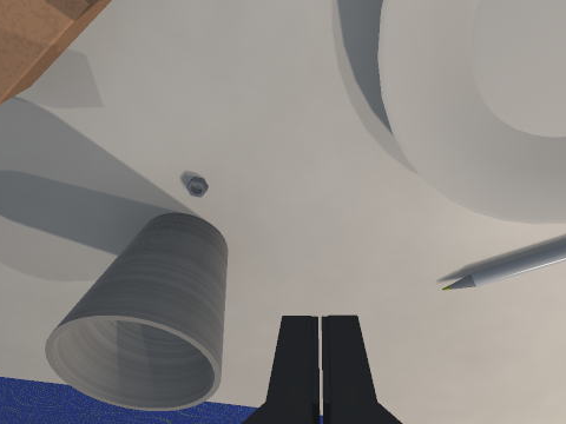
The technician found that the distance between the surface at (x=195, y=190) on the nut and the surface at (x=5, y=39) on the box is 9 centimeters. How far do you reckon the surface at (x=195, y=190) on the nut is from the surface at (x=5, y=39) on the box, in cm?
9 centimeters.
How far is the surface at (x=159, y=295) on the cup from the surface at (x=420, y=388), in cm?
About 23.5 centimeters.
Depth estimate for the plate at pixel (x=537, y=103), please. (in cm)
About 15.3 centimeters.
